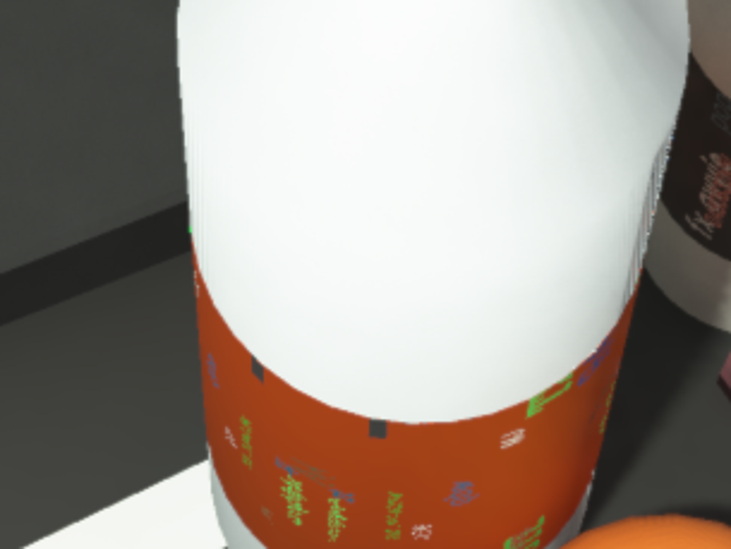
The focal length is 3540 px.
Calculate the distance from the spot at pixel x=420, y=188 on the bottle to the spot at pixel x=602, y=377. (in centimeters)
12.6cm.
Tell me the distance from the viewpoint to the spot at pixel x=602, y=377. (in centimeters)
69.6cm.
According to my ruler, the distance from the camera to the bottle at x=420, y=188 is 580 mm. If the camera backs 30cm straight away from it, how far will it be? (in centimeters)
88cm.
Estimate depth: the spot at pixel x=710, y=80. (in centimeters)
73.4cm.
